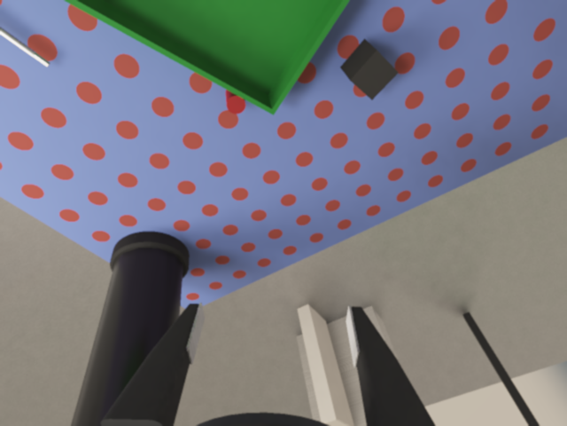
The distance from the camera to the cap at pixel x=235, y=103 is 27.8 centimeters.
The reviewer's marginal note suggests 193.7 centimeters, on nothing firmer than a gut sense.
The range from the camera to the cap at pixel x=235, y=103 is 27.8 centimeters.
